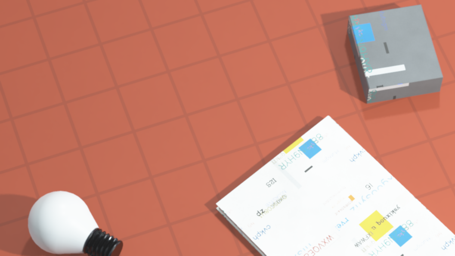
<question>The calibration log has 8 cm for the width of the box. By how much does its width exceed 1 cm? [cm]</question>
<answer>7</answer>
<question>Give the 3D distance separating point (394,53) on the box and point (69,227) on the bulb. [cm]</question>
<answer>37</answer>
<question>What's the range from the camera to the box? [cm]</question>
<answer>161</answer>
